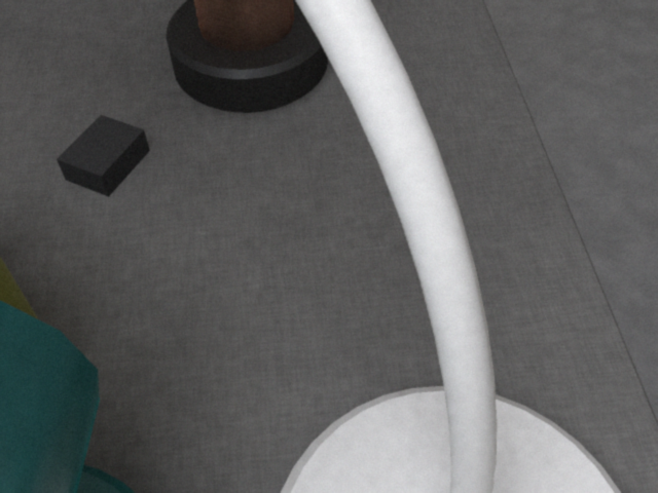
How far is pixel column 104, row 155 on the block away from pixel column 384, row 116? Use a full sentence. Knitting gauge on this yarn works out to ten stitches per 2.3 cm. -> In the real scene, pixel column 104, row 155 on the block and pixel column 384, row 116 are separated by 31 cm, point to point.
